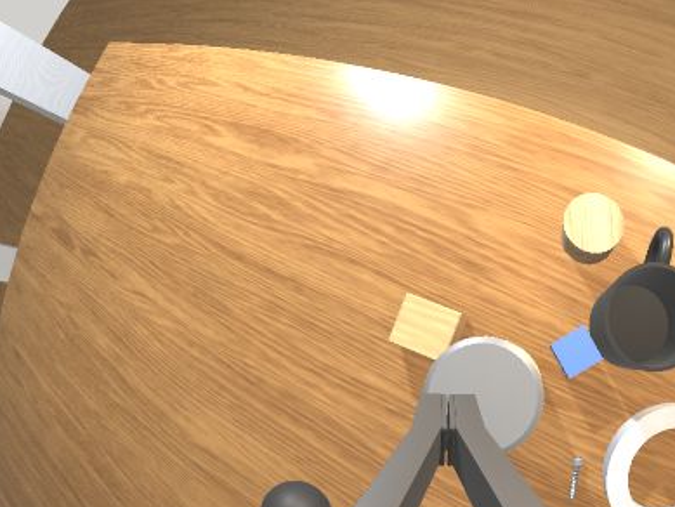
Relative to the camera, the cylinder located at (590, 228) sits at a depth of 29.3 centimeters.
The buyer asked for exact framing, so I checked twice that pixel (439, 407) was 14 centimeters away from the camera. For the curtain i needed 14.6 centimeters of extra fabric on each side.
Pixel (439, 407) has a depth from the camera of 14 centimeters.
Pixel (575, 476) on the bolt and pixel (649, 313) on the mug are 16 centimeters apart.
